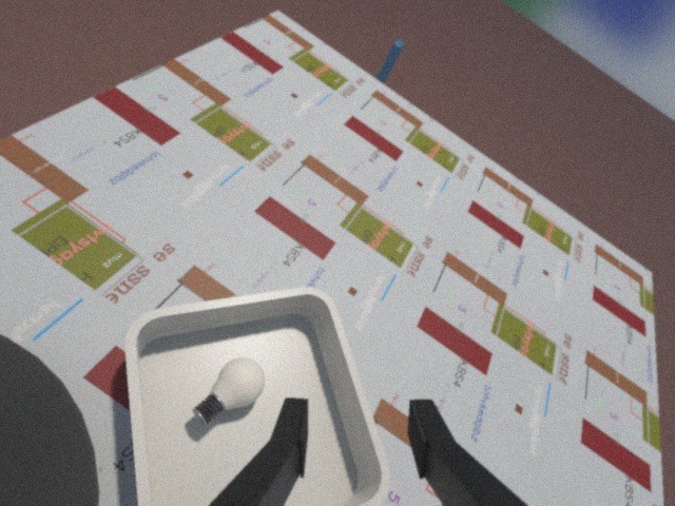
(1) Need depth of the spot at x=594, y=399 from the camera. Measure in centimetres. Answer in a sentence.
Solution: The camera sees the spot at x=594, y=399 at a depth of 36.9cm.
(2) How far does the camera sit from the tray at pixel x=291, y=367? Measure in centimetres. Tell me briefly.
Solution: The tray at pixel x=291, y=367 is at a depth of 27.9cm.
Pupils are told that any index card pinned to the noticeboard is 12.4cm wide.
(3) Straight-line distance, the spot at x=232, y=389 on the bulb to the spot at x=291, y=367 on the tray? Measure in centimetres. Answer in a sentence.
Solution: Going straight from the spot at x=232, y=389 on the bulb to the spot at x=291, y=367 on the tray covers 5.5cm.
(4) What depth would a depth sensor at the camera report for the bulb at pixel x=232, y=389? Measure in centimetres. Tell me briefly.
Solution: The bulb at pixel x=232, y=389 sits 23.3cm from the camera.
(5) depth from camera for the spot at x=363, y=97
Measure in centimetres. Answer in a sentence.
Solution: In camera coordinates, the spot at x=363, y=97 has a depth of 49cm.
